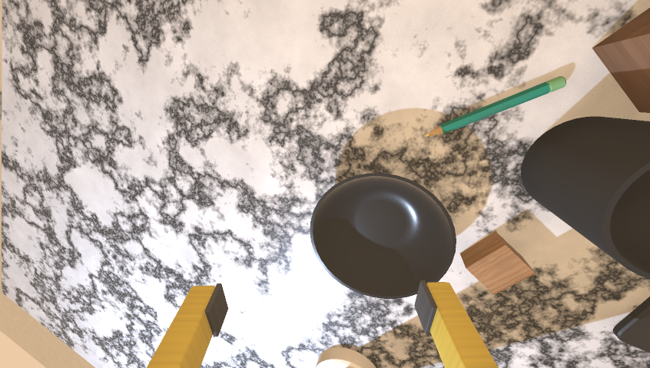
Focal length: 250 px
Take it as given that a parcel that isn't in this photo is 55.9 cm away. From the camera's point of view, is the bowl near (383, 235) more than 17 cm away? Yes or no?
yes
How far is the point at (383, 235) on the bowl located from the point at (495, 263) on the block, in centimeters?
10.3 cm
